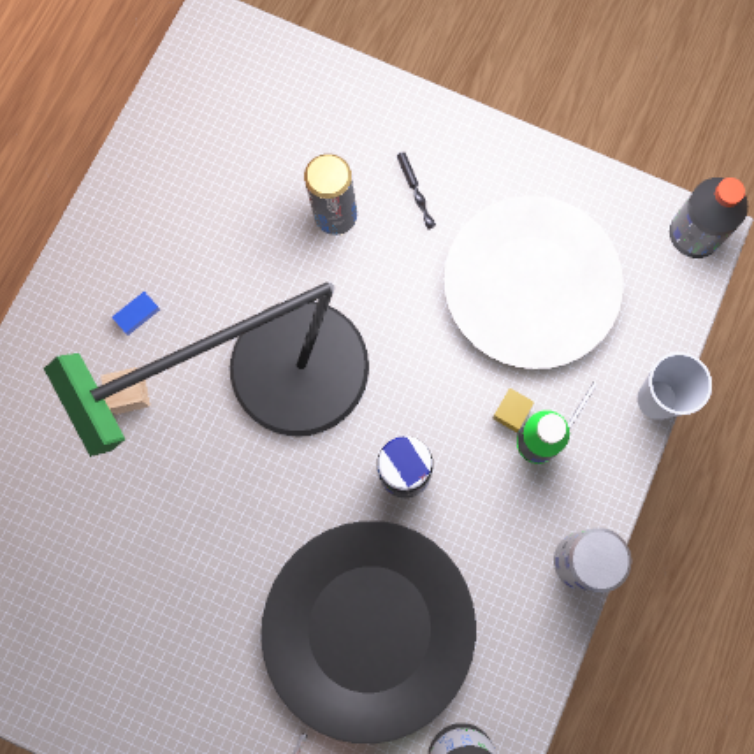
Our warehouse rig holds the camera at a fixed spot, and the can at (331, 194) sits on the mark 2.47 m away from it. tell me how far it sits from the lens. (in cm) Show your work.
Distance from the camera: about 247.0 cm (from the question)
Answer: 247.0 cm
